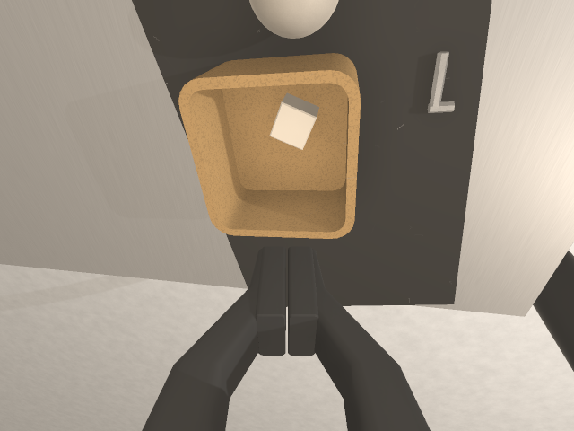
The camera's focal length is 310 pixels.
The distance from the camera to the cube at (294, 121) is 23.7 cm.
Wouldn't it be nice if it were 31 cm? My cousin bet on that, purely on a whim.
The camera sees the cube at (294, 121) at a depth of 23.7 cm.
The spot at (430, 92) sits 24 cm from the camera.
